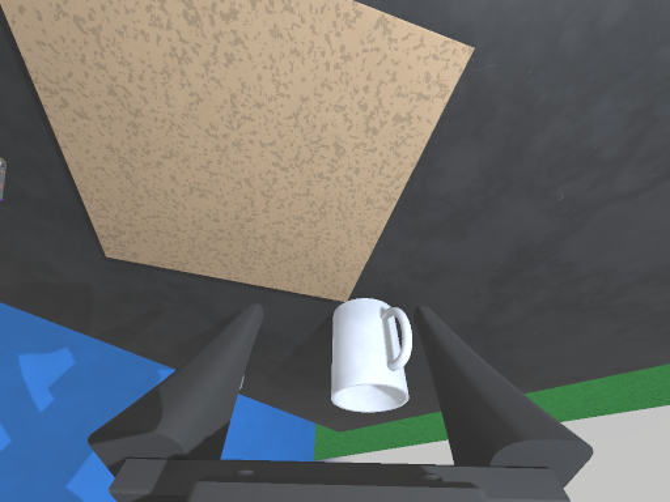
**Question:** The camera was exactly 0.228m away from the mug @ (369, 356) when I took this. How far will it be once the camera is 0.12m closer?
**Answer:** 0.108m

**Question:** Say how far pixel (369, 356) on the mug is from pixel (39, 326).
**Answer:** 0.469m

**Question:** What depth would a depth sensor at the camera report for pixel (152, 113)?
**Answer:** 0.142m

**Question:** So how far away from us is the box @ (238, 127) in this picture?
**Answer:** 0.146m

